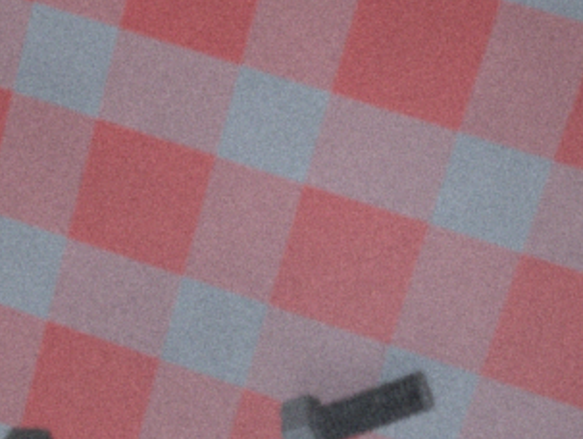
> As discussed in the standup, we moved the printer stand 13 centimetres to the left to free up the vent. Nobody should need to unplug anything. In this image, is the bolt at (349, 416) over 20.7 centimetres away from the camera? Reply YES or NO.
NO.
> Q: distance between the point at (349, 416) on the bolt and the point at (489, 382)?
2.8 centimetres.
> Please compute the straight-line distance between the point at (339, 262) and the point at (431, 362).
2.7 centimetres.
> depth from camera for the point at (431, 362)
14.5 centimetres.
